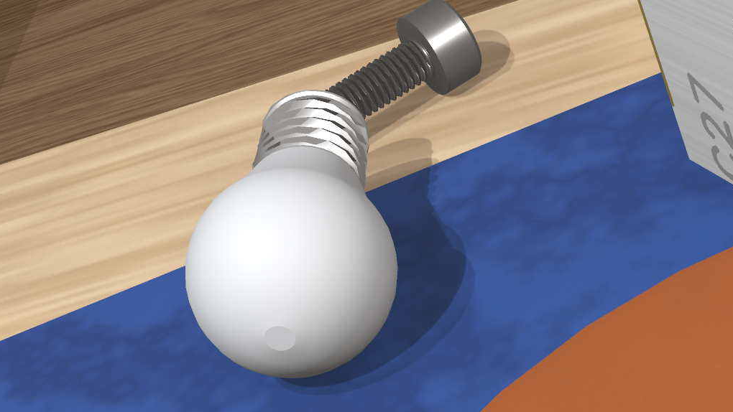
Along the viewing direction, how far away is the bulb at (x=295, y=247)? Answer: It's about 308 mm away.
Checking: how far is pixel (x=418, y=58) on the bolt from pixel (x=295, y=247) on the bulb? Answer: 109 mm or so.
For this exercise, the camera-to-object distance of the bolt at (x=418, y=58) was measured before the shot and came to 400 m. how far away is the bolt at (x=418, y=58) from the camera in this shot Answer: I think there's been a mix-up: it looks like 403 mm, not 400 m.
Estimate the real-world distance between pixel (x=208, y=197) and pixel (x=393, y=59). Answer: About 61 mm, straight-line.
